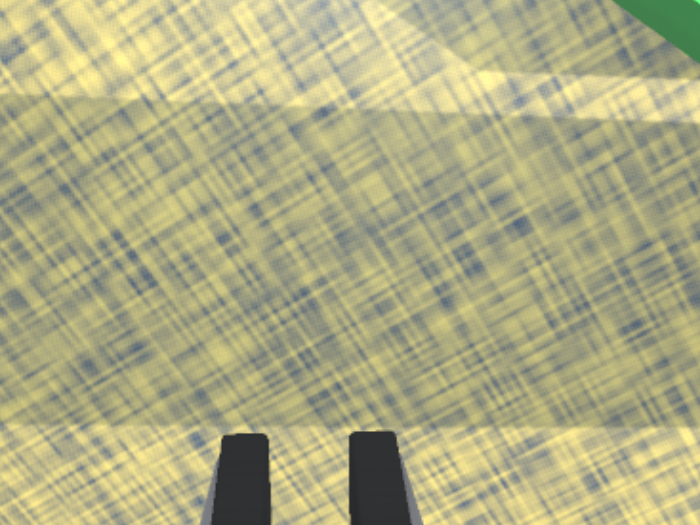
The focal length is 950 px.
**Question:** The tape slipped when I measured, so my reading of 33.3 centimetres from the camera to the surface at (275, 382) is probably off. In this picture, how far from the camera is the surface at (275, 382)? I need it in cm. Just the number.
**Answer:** 27

